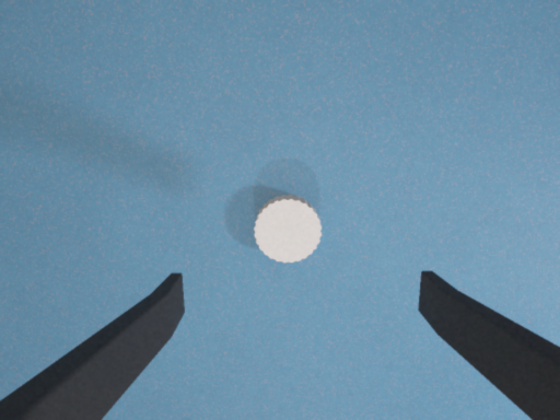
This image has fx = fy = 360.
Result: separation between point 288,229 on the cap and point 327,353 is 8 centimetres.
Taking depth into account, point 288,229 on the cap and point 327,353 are 8 centimetres apart.
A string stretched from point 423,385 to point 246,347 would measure 10 centimetres.
